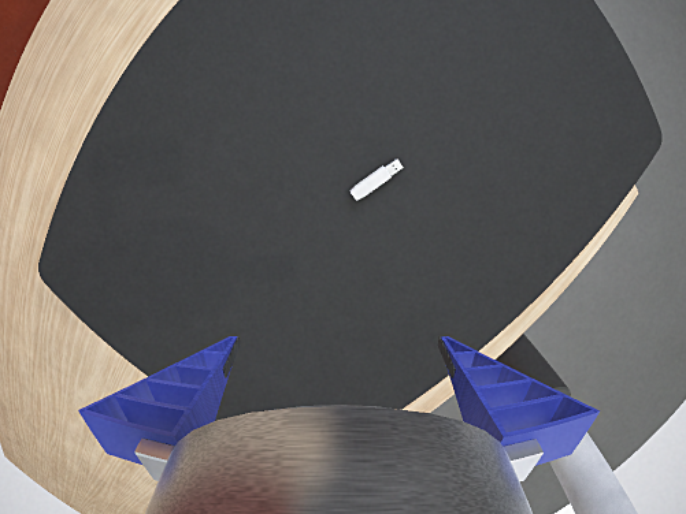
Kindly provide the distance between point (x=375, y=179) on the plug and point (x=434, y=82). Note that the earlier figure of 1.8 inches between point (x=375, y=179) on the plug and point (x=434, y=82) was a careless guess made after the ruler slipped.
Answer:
I get 3.7 inches.
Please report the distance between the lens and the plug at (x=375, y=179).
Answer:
Maybe 9.3 inches.
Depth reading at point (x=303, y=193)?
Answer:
It's about 9.9 inches away.
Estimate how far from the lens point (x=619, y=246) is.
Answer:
It's 43.1 inches away.
